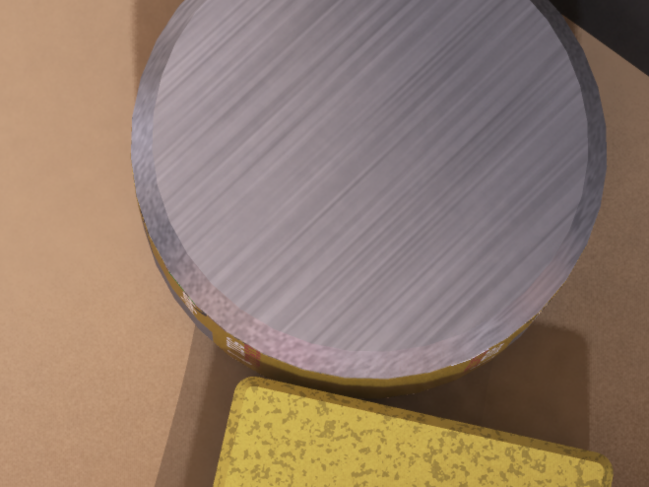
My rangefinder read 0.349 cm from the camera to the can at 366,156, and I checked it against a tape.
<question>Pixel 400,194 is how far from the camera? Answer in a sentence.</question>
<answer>The depth is 0.347 m.</answer>
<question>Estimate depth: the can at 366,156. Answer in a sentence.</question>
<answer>Roughly 0.349 m. The 0.349 cm figure must have the wrong number or unit.</answer>
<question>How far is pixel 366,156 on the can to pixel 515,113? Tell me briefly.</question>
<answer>Roughly 0.028 m in a straight line.</answer>
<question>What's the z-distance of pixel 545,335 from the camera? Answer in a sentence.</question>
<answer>I'd estimate 0.379 m.</answer>
